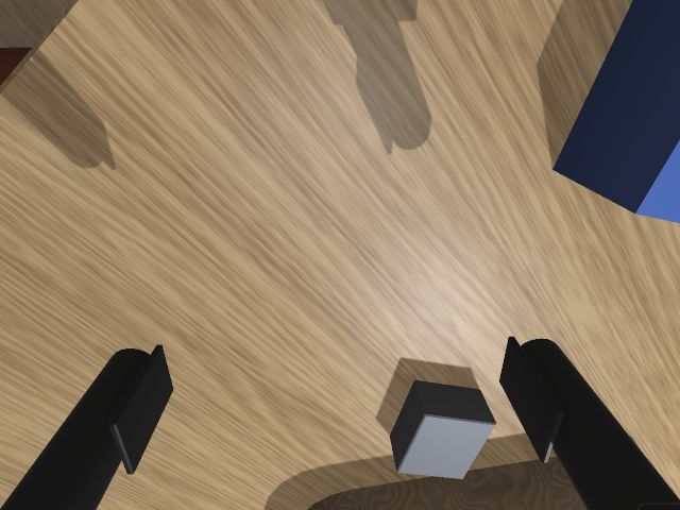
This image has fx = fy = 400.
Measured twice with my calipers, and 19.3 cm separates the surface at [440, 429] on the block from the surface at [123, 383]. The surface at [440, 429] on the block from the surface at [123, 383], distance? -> 19.3 cm.
